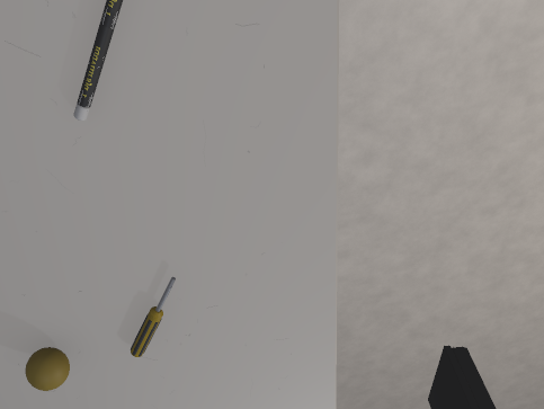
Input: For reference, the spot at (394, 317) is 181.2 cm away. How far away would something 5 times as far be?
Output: That would be 906 cm.
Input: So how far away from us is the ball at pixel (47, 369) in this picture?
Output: 48.4 cm from the camera.
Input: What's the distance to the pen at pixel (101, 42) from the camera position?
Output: The depth is 32.7 cm.
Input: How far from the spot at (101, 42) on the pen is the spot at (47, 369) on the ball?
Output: Straight line: 31 cm.
